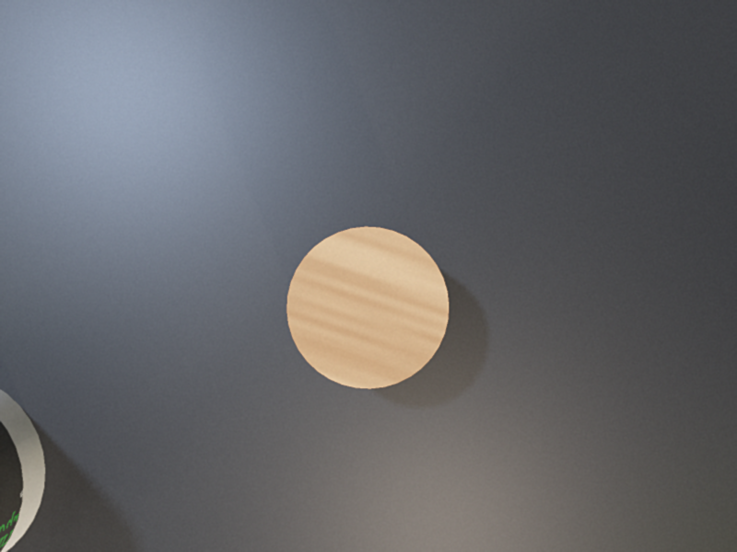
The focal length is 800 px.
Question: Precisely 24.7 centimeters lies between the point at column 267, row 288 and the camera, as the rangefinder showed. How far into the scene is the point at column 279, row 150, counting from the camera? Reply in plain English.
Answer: The camera is 24.7 centimeters from the point at column 279, row 150.

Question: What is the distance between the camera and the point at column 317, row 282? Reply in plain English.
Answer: The camera is 20.5 centimeters from the point at column 317, row 282.

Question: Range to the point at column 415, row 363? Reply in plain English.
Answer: 20.5 centimeters from the camera.

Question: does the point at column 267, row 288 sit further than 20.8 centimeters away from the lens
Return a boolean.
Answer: True

